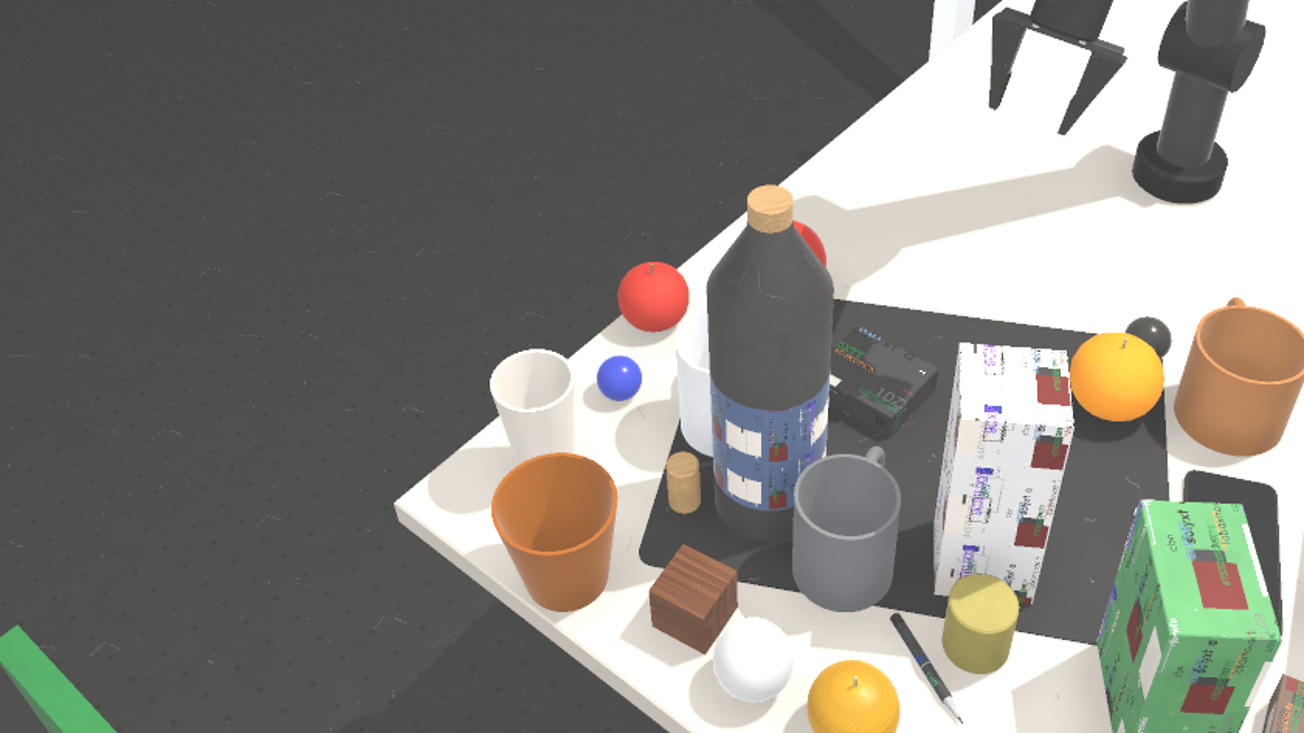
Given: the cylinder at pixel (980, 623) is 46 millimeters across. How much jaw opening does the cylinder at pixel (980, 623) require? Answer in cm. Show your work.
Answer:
Physical span = 4.6 cm, as given
Answer: 4.6 cm
